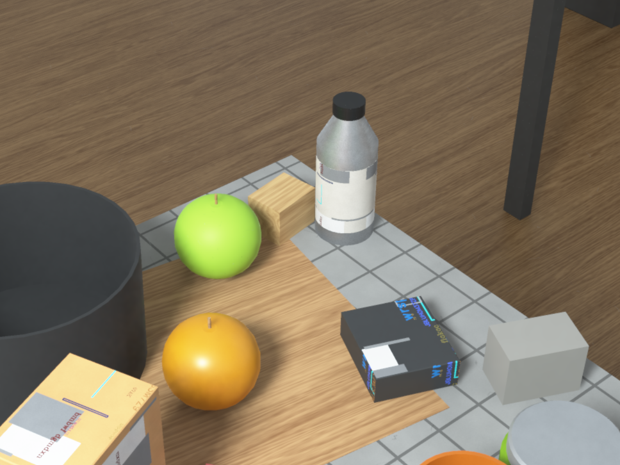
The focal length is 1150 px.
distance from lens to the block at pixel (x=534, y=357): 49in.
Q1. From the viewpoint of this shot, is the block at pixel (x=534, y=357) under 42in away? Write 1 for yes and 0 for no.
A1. 0

